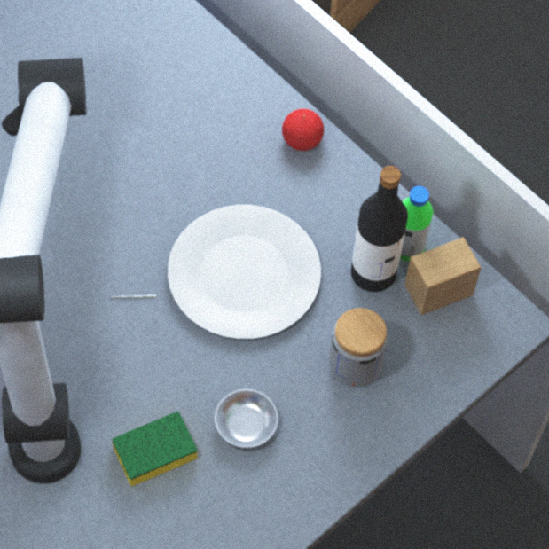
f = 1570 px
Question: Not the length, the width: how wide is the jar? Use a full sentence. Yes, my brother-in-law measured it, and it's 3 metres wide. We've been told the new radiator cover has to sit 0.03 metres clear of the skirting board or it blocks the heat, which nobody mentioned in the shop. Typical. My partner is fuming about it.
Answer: Roughly 0.08 metres. The 3 metres figure must have the wrong number or unit.

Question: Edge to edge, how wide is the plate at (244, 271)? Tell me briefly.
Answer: Probably around 0.25 metres.

